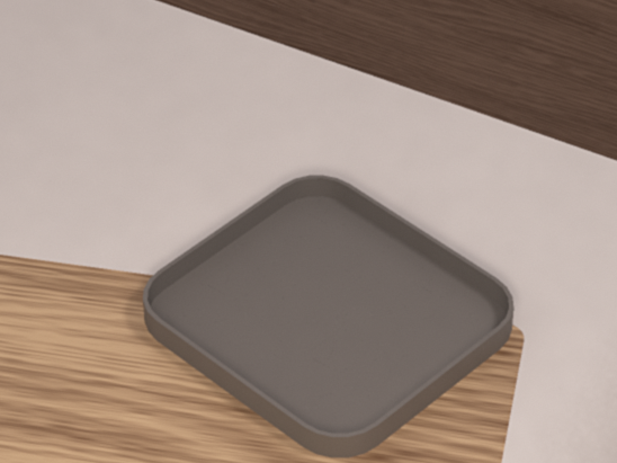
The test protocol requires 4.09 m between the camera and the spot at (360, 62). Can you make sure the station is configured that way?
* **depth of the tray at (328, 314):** 1.71 m
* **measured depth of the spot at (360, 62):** 2.96 m
